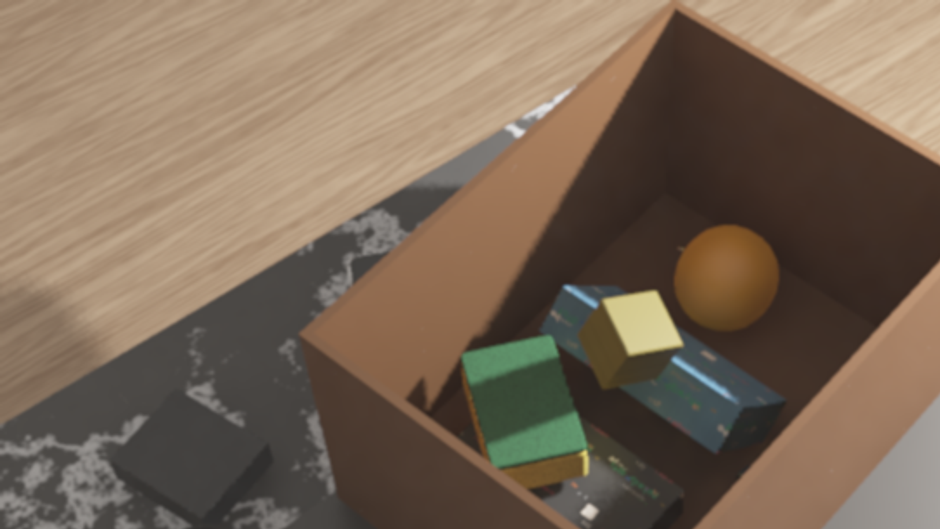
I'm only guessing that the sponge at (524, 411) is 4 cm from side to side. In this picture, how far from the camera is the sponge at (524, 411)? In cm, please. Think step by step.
Physical size ≈ 7.3 cm
Opposite edges: (475, 428), (570, 401)
Size in the image = sqrt((570 - 475)^2 + (428 - 401)^2) = 99 px
Focal length ≈ 1820 px
Depth = focal length * physical size / size in the image = 1820 * 7.3 / 99 = 134.2 cm
